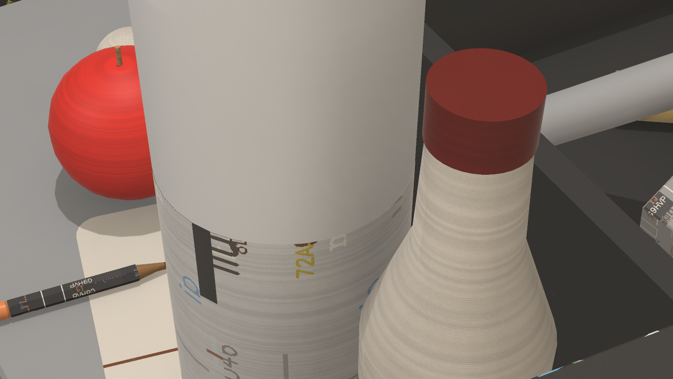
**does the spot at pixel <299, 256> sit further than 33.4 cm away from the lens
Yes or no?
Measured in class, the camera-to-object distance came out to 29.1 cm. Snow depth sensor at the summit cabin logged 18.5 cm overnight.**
no

